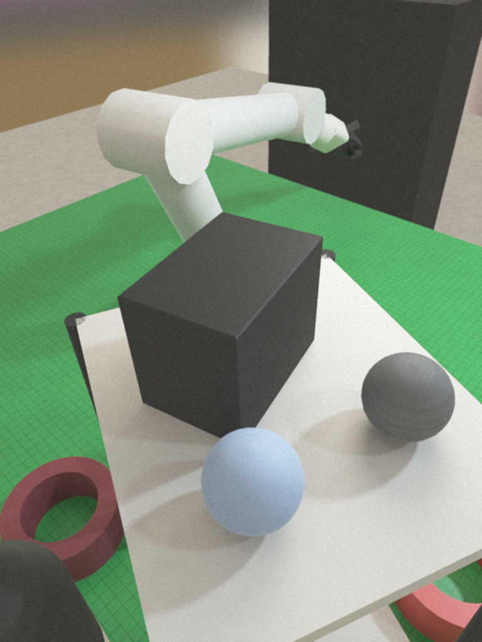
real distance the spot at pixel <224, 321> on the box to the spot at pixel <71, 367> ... 22.2in
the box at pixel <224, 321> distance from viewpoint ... 8in
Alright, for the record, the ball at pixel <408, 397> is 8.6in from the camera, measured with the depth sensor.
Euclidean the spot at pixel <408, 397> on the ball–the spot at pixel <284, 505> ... 2.9in
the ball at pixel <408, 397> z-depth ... 8.6in
